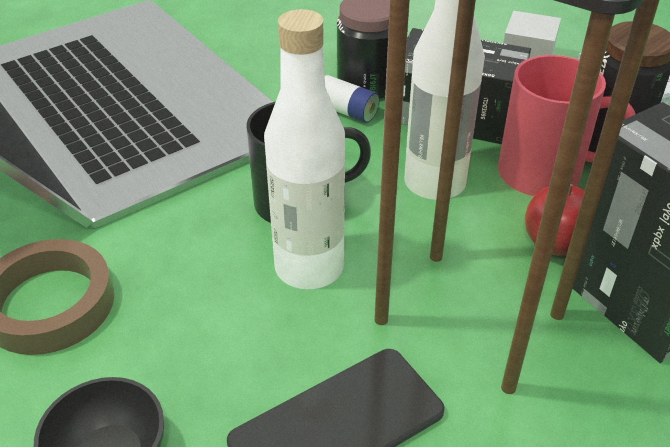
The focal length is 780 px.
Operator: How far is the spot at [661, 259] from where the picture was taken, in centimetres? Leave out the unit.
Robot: 55.4
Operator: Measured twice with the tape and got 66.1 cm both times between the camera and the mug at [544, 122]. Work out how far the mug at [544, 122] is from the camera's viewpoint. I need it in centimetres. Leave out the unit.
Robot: 66.1
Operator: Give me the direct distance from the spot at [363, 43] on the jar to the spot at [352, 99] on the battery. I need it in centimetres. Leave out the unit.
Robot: 5.6
